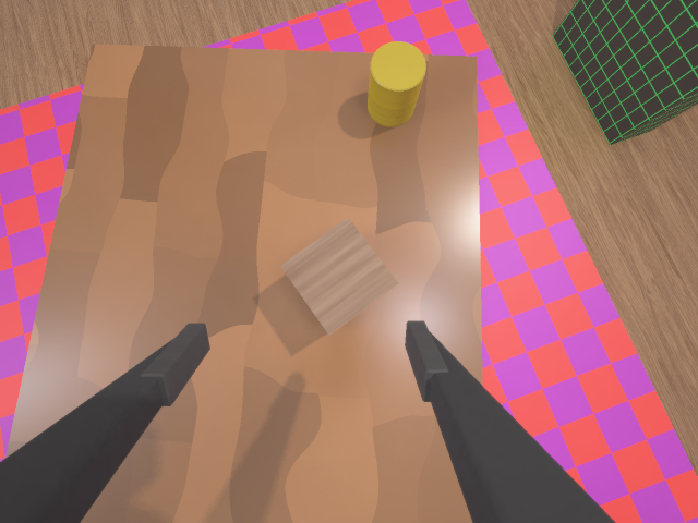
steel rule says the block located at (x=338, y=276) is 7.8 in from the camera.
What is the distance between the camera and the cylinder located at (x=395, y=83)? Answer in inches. 9.1
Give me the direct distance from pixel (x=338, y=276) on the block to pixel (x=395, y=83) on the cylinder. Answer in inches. 6.3
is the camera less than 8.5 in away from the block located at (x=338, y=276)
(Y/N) Y
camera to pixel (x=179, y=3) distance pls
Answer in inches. 62.1
